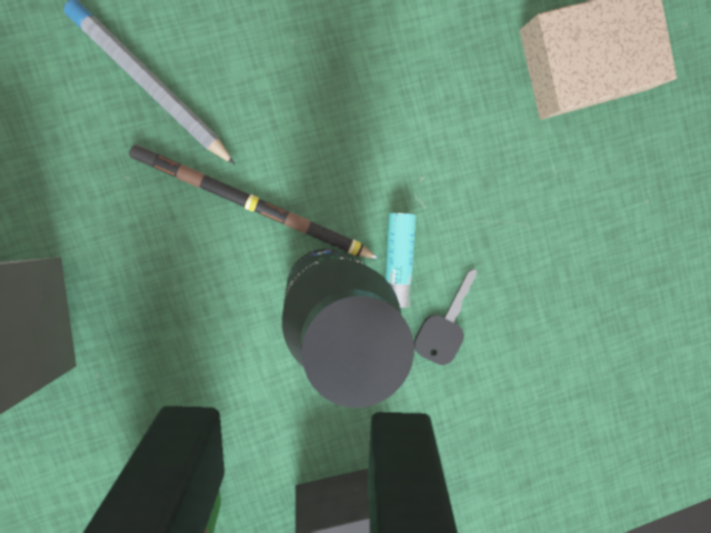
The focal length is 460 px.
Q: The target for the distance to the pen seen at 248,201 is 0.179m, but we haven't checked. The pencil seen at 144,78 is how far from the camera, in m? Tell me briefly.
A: Depth: 0.223m.
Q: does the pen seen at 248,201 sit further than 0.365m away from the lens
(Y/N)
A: N.
